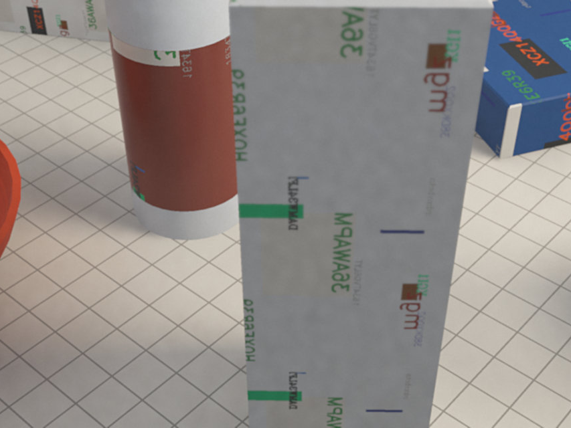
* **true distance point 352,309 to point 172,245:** 7.4 inches
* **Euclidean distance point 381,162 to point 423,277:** 1.2 inches
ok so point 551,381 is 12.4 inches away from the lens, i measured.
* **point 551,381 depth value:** 12.4 inches
